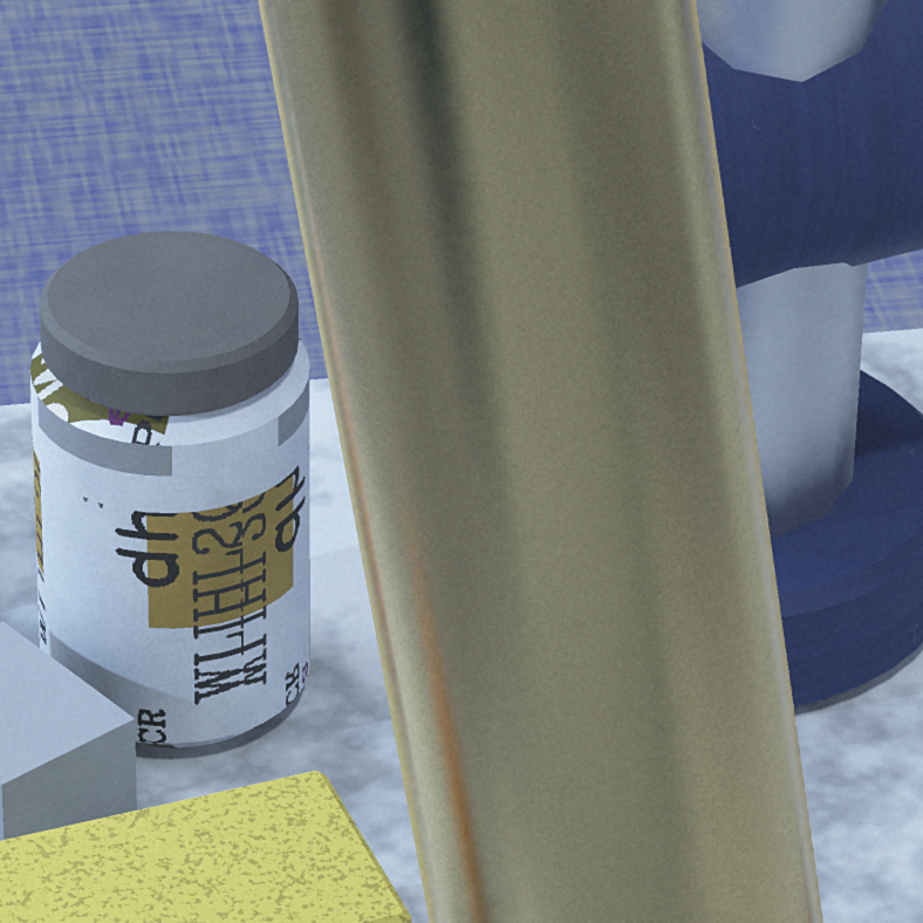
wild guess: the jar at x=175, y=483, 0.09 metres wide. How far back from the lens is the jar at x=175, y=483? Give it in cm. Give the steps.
Physical span ≈ 6.4 cm
Opposite edges: (34, 489), (309, 489)
Span in the image = 309 - 34 = 275 px
Focal length ≈ 5370 px
Distance from the camera = focal length · physical span / span in the image = 5370 · 6.4 / 275 = 125.0 cm
